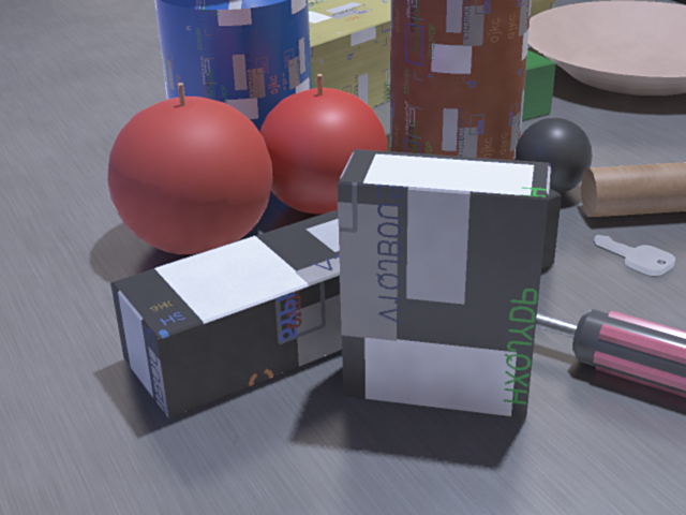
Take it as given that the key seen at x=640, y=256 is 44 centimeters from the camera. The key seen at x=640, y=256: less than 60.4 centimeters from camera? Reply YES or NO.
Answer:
YES
